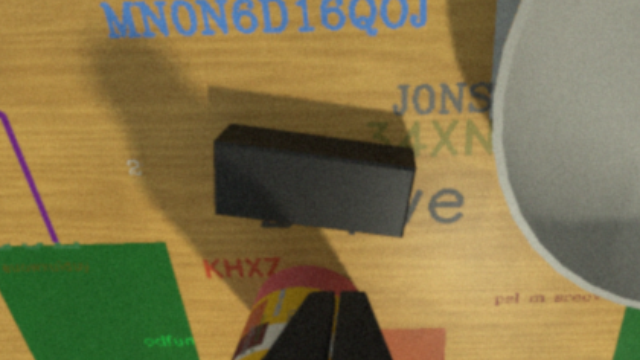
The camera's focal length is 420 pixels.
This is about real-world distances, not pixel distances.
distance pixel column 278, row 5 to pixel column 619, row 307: 21.2 centimeters
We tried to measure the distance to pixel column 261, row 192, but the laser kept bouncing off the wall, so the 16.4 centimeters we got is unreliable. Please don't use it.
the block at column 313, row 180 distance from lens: 15.9 centimeters
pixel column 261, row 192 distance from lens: 16.5 centimeters
